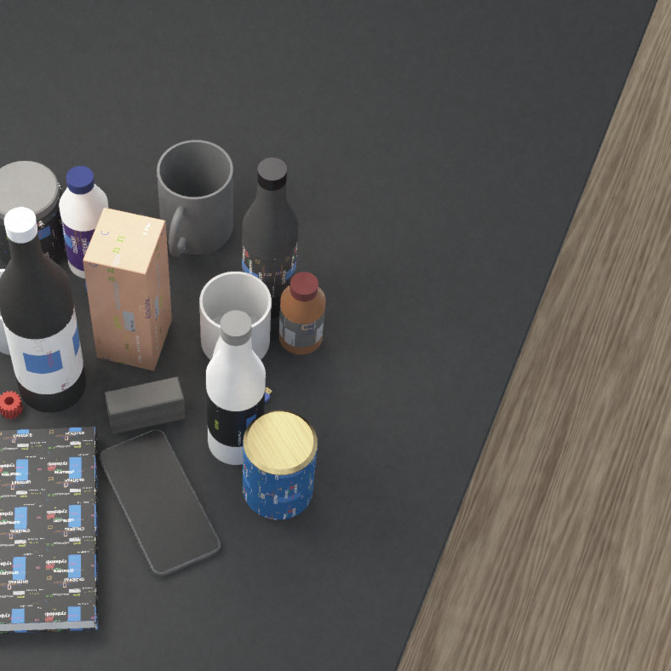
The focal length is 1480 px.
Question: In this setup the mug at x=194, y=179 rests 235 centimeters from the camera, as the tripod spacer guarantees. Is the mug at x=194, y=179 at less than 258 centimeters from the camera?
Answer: yes

